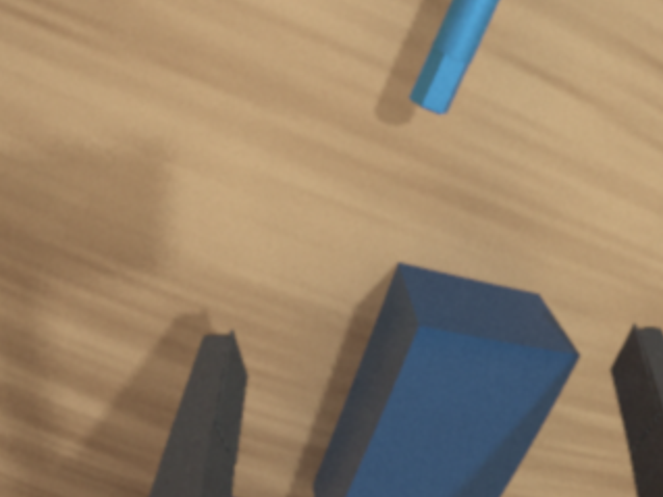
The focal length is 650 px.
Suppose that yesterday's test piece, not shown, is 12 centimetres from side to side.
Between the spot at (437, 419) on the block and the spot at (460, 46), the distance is 7 centimetres.
